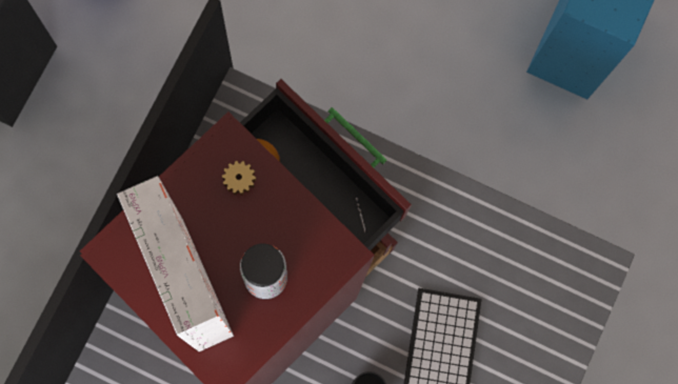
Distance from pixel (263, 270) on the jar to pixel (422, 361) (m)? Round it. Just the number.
0.8

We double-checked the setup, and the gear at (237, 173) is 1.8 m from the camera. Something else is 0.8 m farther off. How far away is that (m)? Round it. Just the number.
2.6

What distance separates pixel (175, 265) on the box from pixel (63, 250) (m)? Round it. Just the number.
1.8

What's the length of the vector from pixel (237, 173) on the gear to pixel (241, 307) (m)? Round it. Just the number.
0.2

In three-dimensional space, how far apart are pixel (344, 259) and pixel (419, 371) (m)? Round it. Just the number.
0.7

